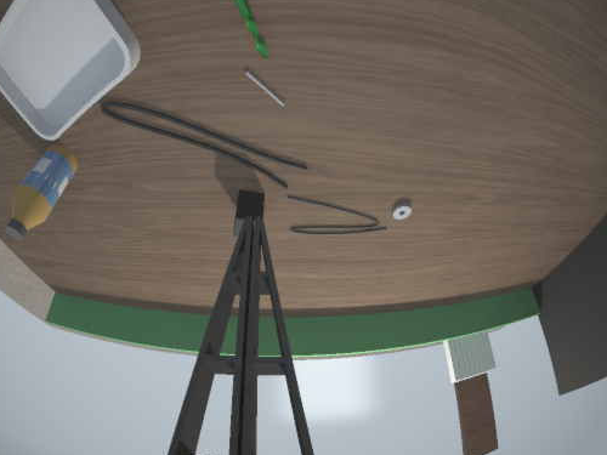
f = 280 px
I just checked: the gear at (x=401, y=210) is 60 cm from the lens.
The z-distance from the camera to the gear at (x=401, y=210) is 60 cm.
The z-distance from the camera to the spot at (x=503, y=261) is 90.2 cm.
